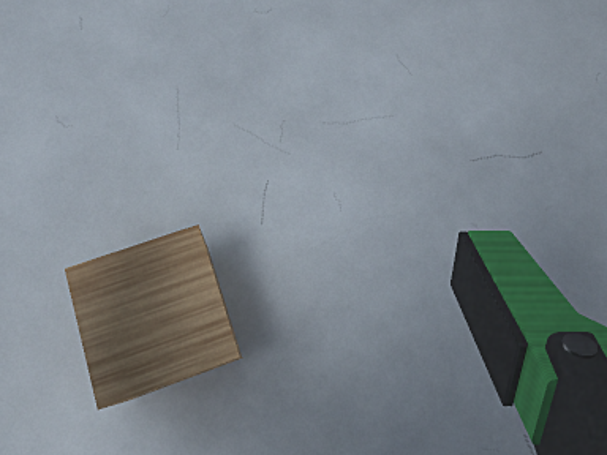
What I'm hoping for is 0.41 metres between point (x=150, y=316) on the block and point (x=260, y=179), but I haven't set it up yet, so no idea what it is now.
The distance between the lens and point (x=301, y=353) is 0.22 metres.
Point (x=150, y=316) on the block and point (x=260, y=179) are 0.08 metres apart.
